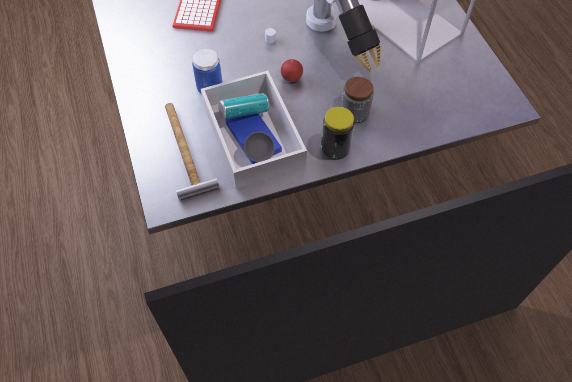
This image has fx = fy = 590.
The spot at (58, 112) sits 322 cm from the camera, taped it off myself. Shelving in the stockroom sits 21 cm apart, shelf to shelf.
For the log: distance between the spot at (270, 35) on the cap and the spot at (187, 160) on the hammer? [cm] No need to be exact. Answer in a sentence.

Between the spot at (270, 35) on the cap and the spot at (187, 160) on the hammer, the distance is 63 cm.

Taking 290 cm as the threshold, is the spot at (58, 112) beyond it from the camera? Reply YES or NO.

YES

